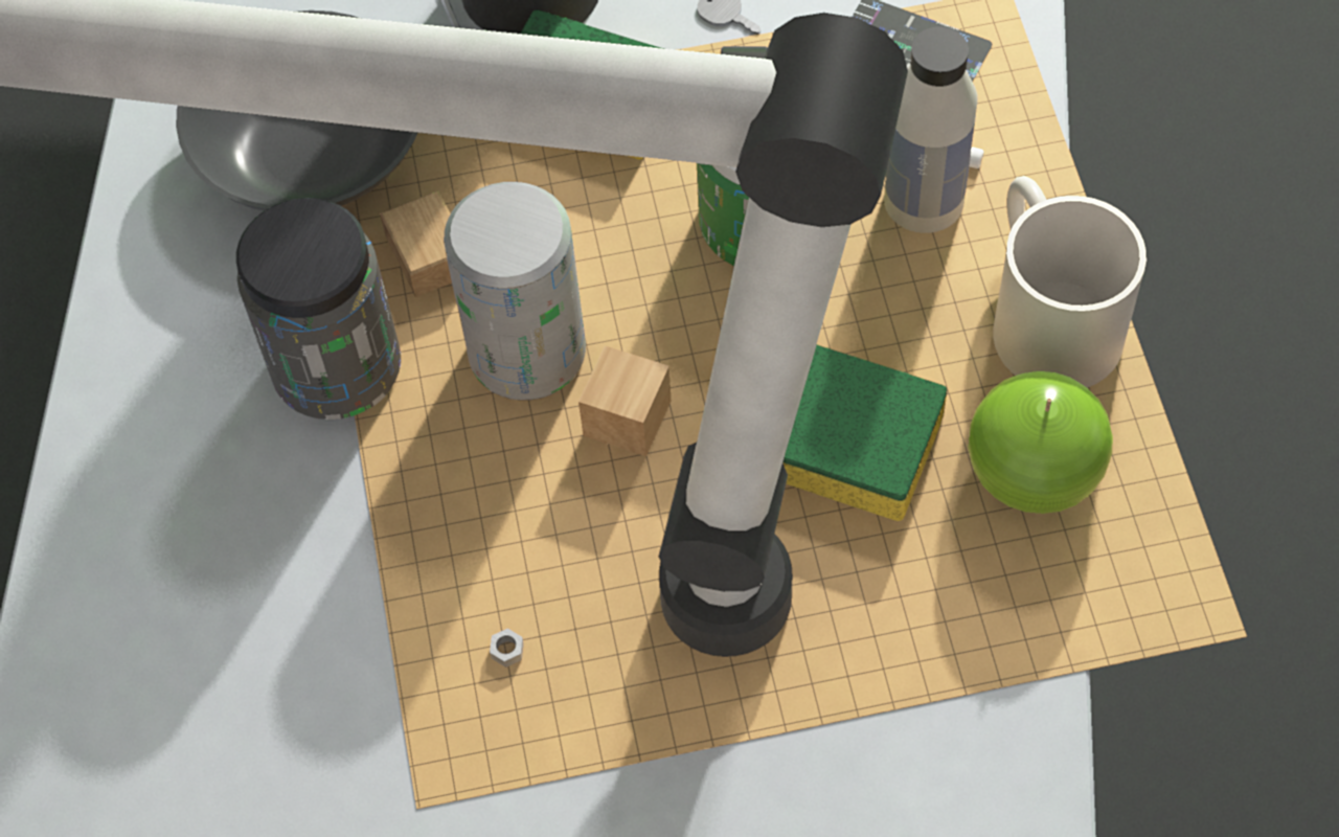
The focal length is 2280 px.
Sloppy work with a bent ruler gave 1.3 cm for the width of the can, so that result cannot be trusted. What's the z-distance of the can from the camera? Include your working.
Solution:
True span ≈ 6.3 cm
Edge pixels: (456, 301), (576, 281)
Span in the image = √((576 - 456)² + (301 - 281)²) = 122 px
Distance = focal length · true span / span in the image = 2280 · 6.3 / 122 = 117.7 cm
